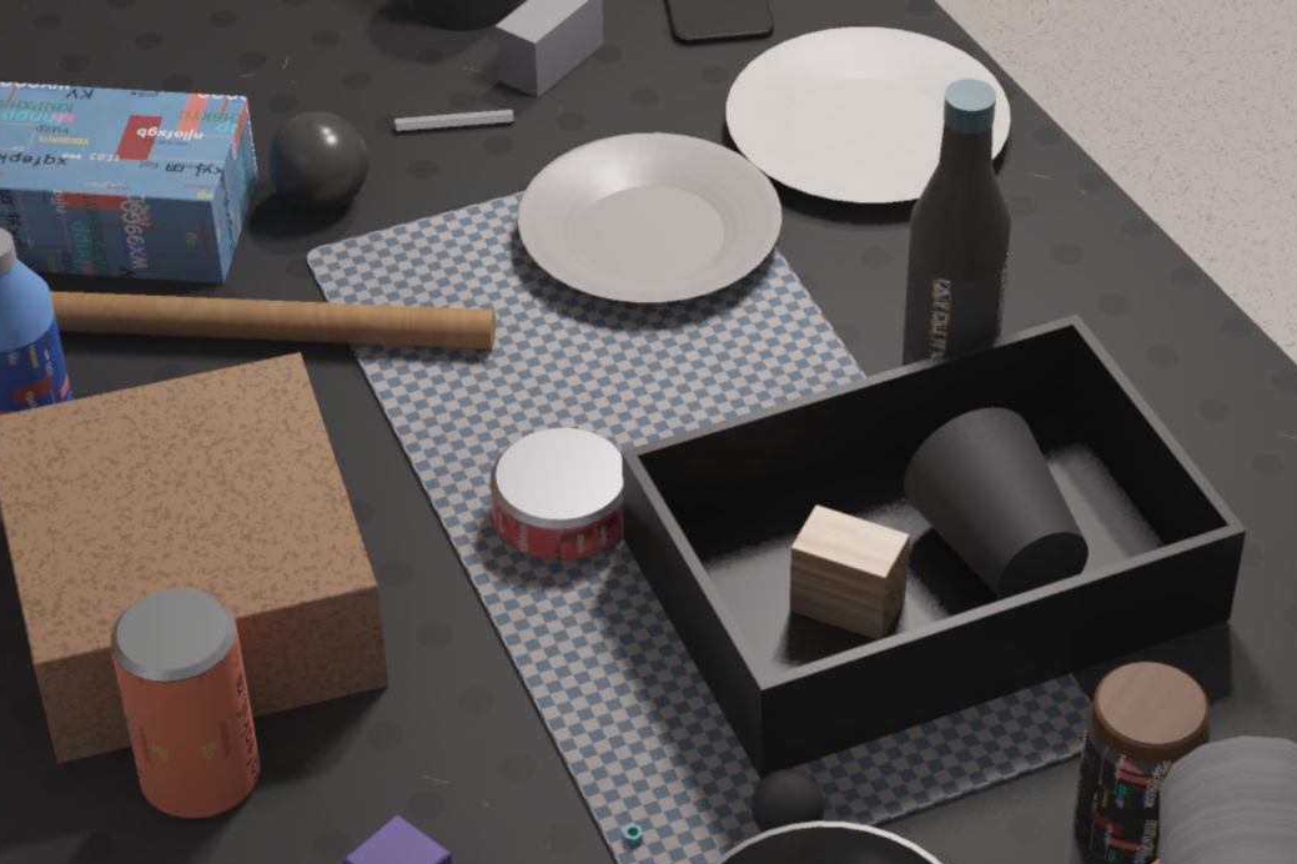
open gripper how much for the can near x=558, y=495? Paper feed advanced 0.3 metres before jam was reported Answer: about 0.08 metres
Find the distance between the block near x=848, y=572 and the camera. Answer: about 1.68 metres
